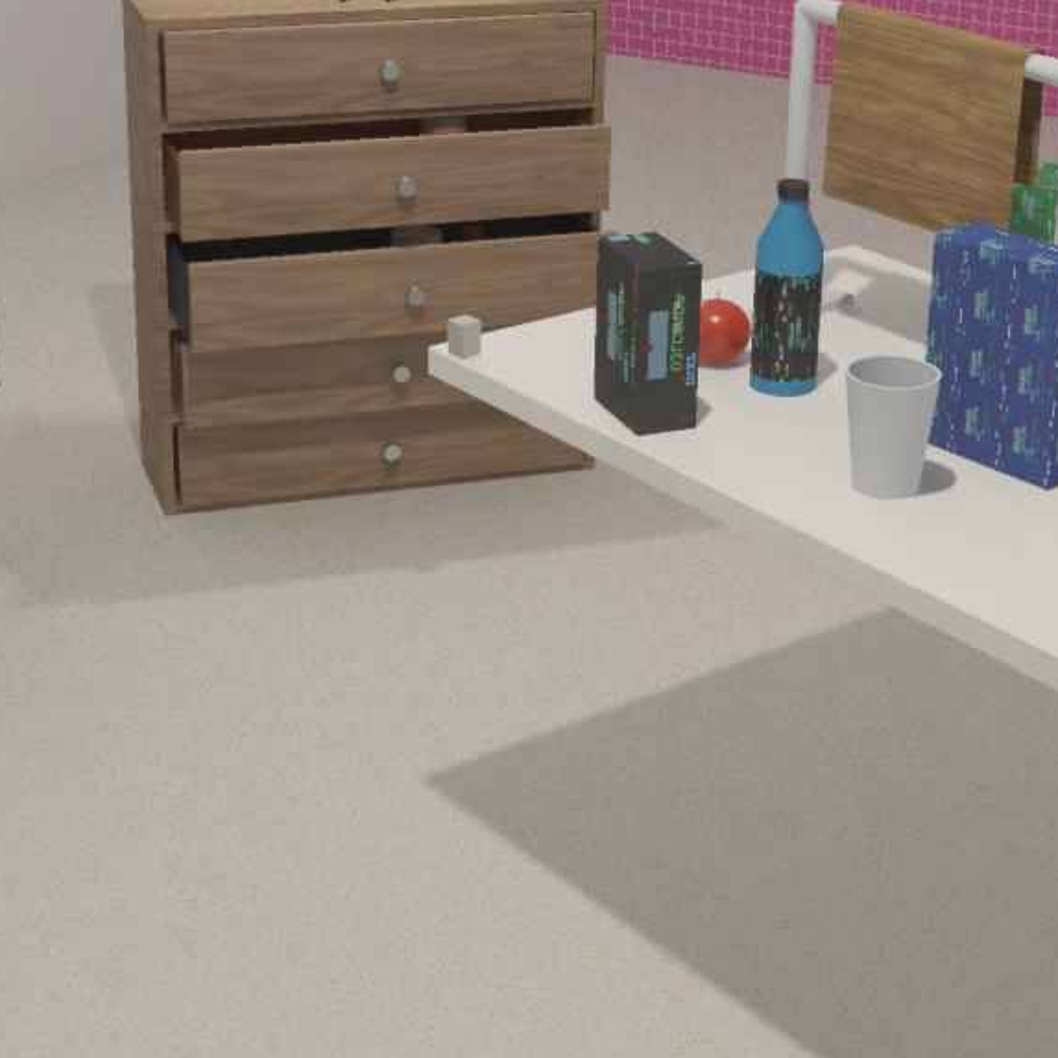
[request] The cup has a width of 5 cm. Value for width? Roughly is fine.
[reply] 5 cm.
